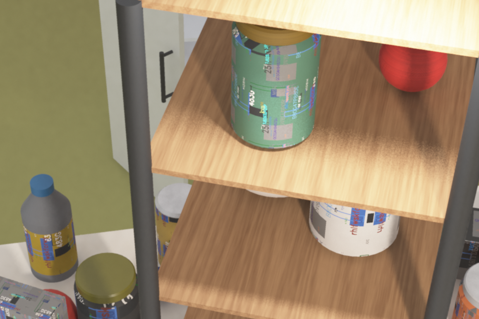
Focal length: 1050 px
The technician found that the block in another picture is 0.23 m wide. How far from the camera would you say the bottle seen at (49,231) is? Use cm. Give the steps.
Actual span: about 6.5 cm
Edges: (24, 232), (73, 223)
Apparent span = sqrt((73 - 24)^2 + (232 - 223)^2) = 50 px
Distance = focal length * actual span / apparent span = 1050 * 6.5 / 50 = 136.5 cm
